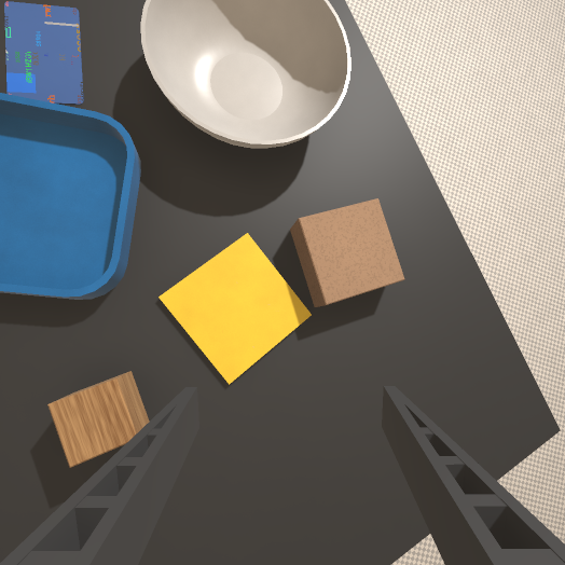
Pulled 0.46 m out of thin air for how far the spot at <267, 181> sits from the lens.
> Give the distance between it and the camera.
0.309 m
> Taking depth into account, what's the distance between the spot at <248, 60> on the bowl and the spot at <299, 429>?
0.333 m
